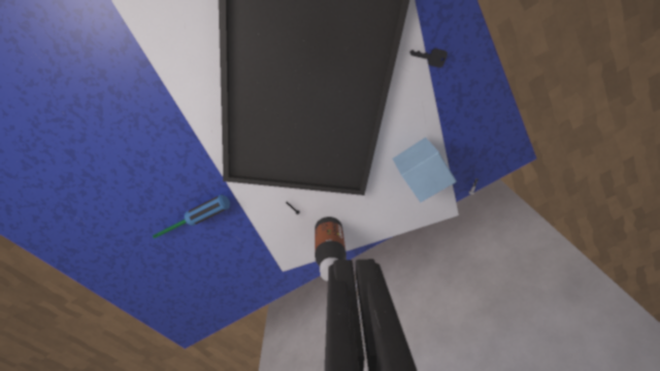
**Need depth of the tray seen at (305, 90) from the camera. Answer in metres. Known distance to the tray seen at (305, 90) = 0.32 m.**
0.32 m

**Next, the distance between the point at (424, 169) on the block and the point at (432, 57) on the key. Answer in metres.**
About 0.113 m

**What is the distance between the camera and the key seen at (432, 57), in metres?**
About 0.31 m

